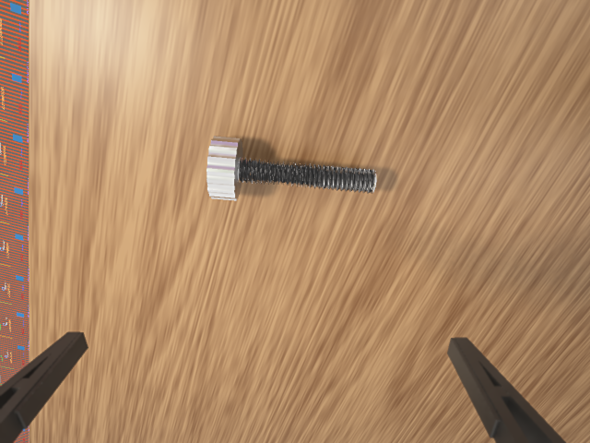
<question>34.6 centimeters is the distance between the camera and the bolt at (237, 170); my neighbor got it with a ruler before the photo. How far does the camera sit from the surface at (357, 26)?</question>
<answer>33.2 centimeters</answer>
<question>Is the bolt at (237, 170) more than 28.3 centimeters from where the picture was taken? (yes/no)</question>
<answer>yes</answer>
